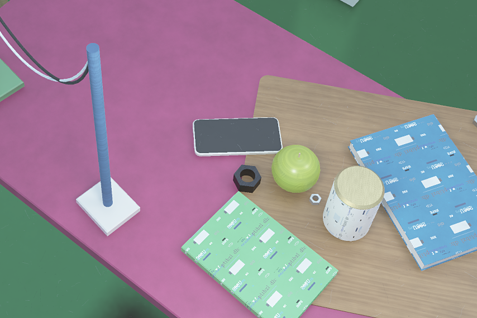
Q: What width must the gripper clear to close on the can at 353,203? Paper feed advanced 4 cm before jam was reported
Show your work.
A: Depth: about 117.3 cm
Edges: (329, 195), (376, 211)
Size in pixels = sqrt((376 - 329)^2 + (211 - 195)^2) = 50 px
Focal length: about 800 px
Real size = depth * size in pixels / focal length = 117.3 * 50 / 800 = 7.3 cm
